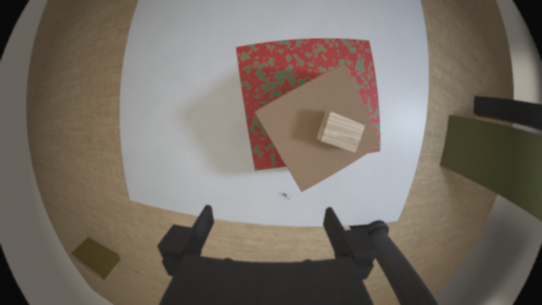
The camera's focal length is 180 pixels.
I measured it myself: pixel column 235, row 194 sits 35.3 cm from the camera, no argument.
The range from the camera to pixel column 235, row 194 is 35.3 cm.
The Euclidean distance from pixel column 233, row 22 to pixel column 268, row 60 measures 10.8 cm.
